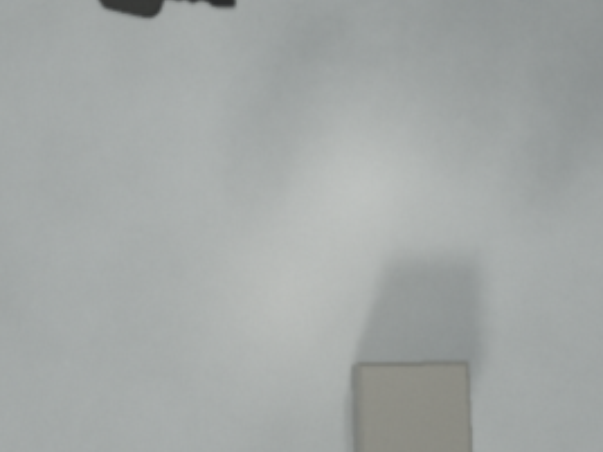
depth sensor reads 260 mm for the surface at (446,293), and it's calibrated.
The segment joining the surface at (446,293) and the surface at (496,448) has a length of 70 mm.
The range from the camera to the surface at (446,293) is 260 mm.
